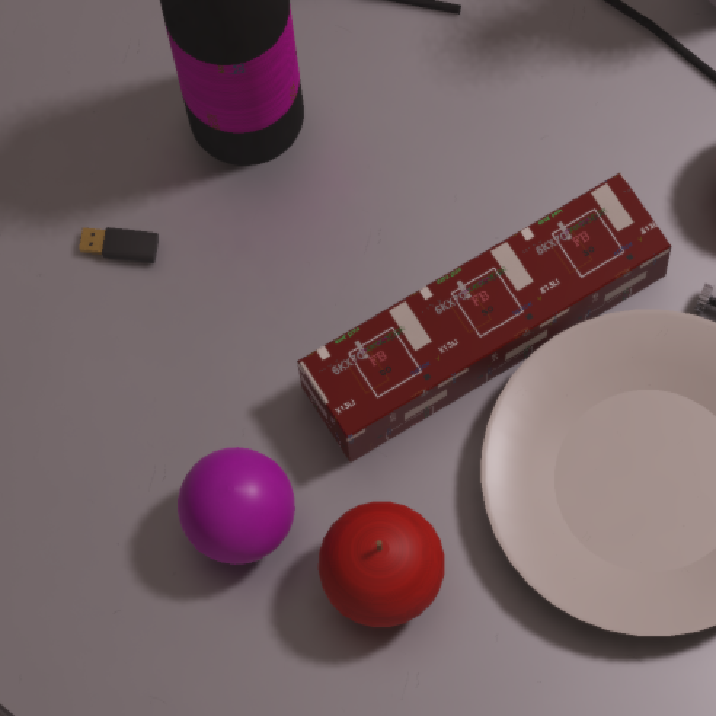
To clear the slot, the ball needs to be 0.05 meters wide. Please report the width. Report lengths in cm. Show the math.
Distance ≈ 123.5 cm
Edge pixels: (194, 464), (276, 546)
Span in pixels = √((276 − 194)² + (546 − 464)²) = 116 px
Focal length ≈ 2580 px
True span = distance × span in pixels ÷ focal length = 123.5 × 116 ÷ 2580 = 5.6 cm
